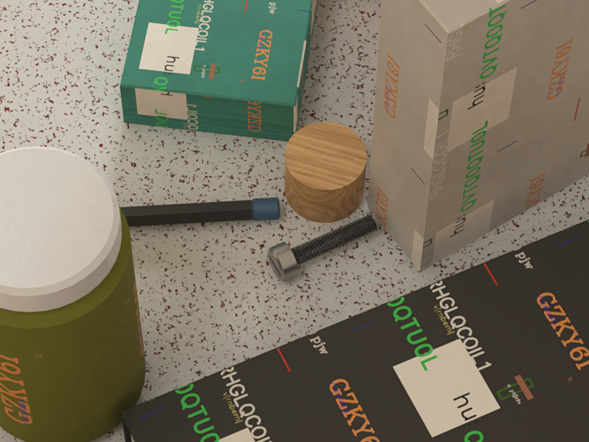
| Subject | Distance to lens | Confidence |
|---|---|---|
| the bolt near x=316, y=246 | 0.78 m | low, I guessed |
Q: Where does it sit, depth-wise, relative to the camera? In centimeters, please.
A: 81.1 cm
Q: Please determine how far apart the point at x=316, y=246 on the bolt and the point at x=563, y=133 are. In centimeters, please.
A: 11 cm
